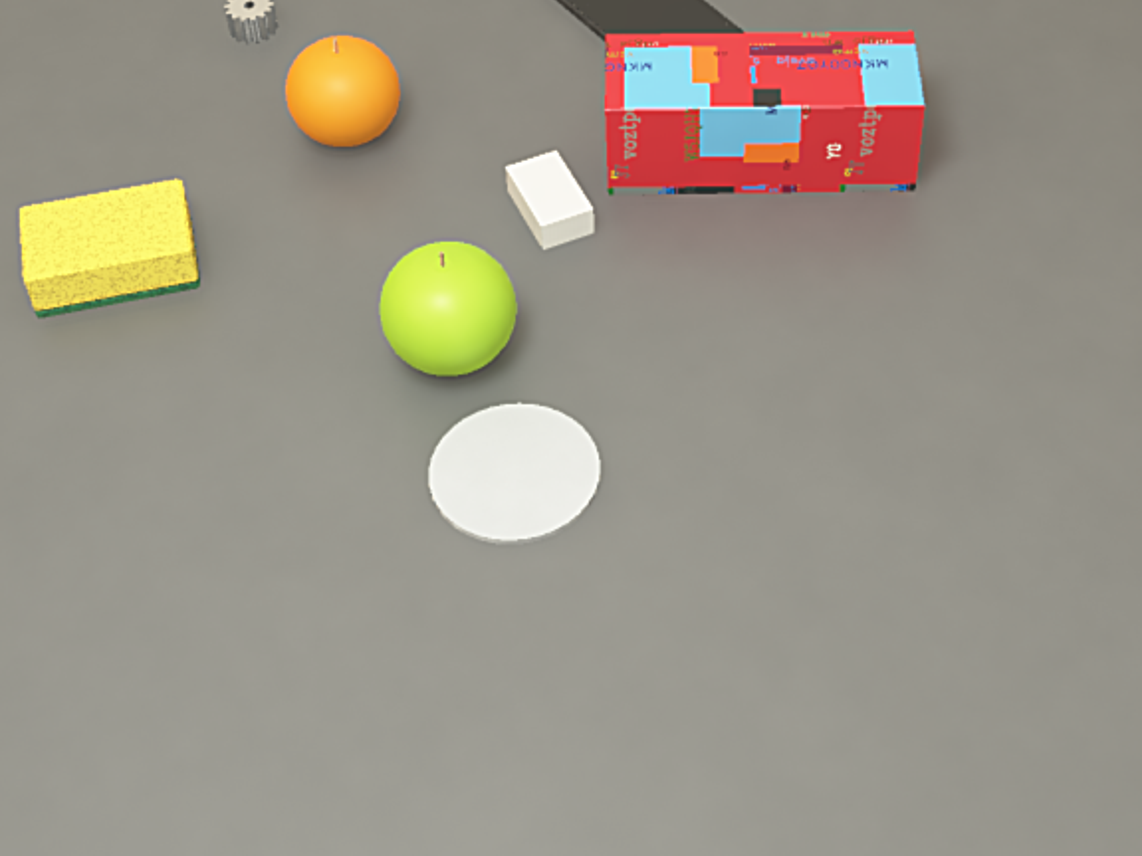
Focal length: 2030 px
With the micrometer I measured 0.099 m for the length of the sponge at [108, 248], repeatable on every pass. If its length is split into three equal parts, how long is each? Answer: 0.033 m
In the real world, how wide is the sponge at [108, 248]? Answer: 0.068 m
